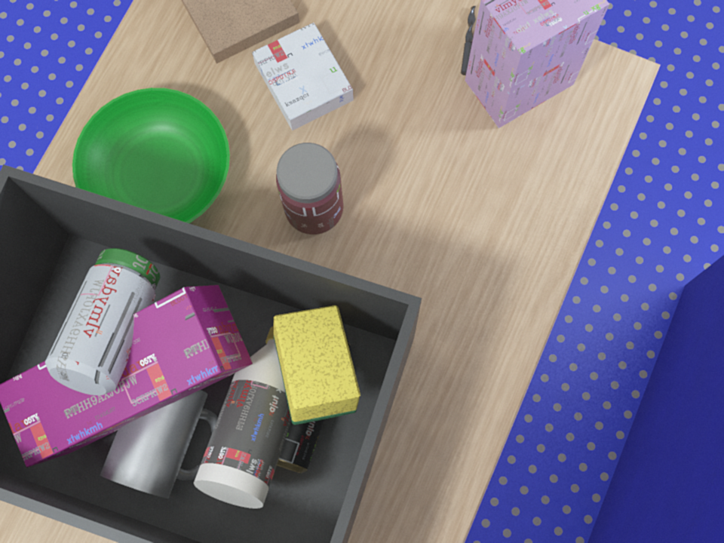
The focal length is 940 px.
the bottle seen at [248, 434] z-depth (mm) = 793
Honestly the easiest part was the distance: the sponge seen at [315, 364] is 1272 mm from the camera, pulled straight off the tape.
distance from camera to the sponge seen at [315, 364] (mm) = 1272
